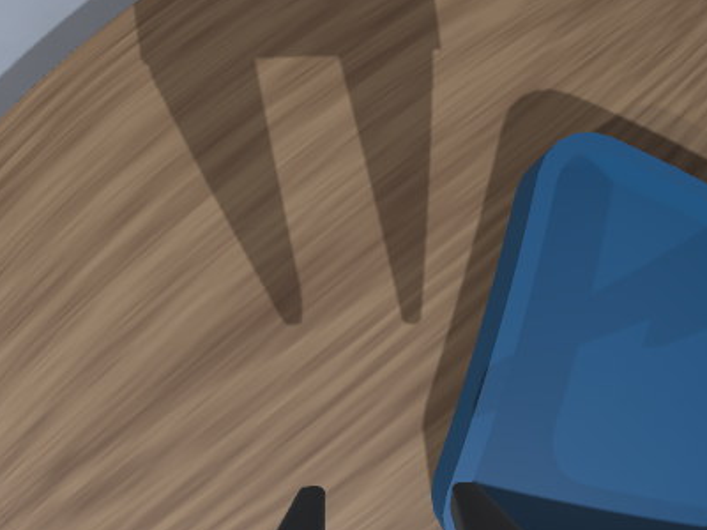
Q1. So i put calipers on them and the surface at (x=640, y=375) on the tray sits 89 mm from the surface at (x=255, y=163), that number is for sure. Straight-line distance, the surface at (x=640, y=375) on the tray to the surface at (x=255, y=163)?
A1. 89 mm

